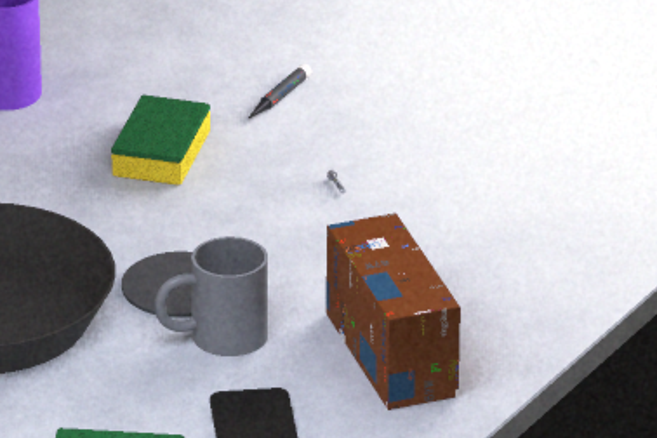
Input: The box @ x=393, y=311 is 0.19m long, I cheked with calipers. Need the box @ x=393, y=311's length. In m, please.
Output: 0.19
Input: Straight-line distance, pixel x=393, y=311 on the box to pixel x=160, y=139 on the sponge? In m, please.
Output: 0.45
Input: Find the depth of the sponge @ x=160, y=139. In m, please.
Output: 4.91
